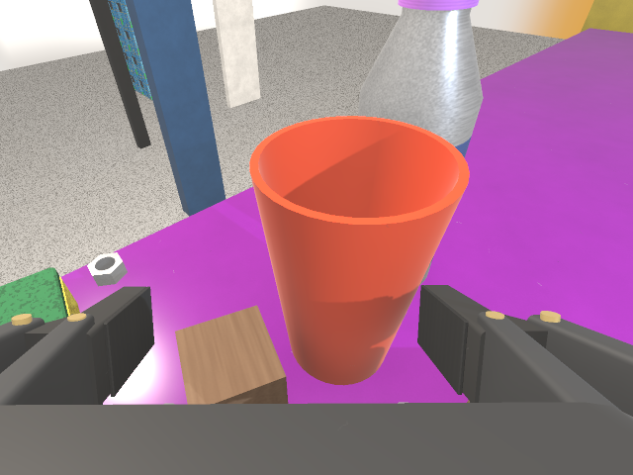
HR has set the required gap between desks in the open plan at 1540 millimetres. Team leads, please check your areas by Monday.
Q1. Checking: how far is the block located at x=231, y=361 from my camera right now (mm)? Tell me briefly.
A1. Maybe 143 millimetres.

